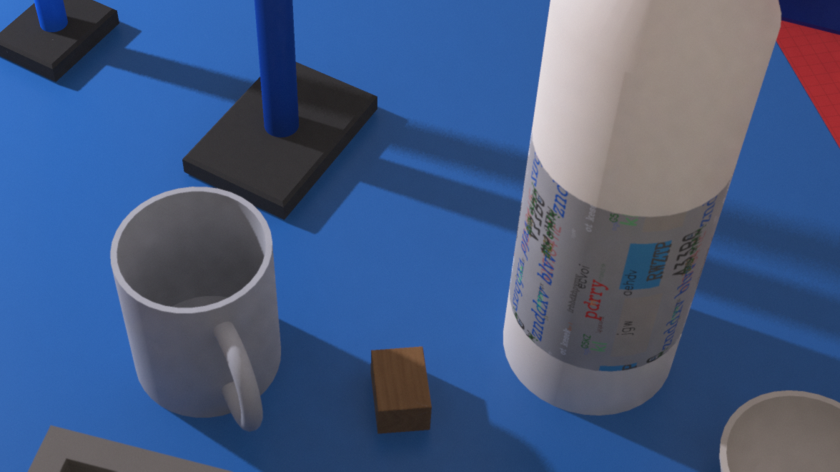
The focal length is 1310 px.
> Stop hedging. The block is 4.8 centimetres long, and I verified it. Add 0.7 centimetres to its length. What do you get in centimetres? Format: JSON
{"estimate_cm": 5.5}
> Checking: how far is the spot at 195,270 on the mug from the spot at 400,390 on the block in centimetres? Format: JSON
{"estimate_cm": 14.9}
